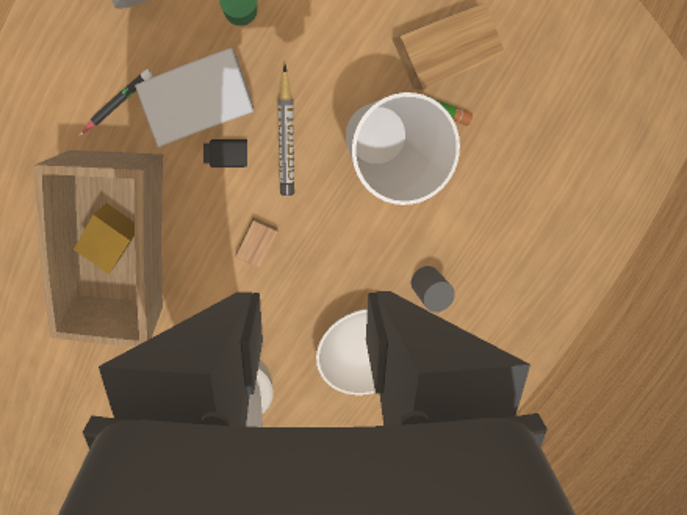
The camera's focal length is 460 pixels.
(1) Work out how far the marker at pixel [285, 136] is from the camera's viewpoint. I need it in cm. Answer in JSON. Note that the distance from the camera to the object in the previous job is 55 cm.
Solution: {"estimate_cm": 40}
